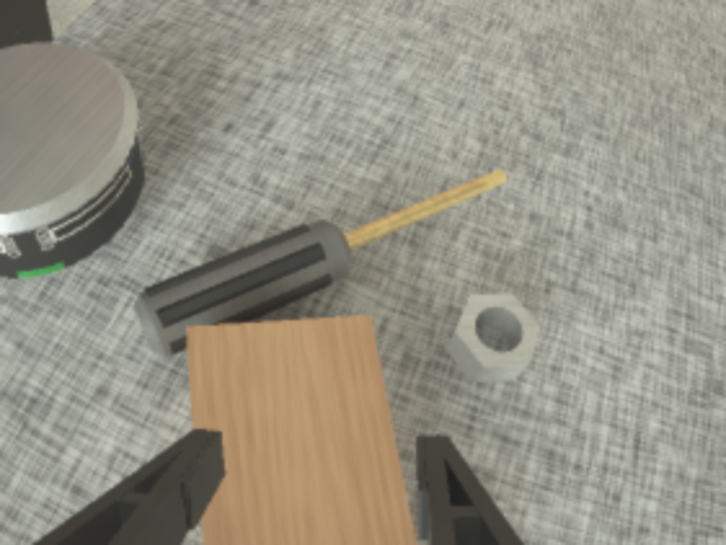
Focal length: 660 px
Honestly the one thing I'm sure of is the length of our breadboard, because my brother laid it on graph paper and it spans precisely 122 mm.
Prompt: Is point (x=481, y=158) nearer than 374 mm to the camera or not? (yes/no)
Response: yes

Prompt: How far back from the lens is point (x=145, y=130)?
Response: Close to 244 mm.

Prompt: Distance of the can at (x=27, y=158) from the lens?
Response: Approximately 187 mm.

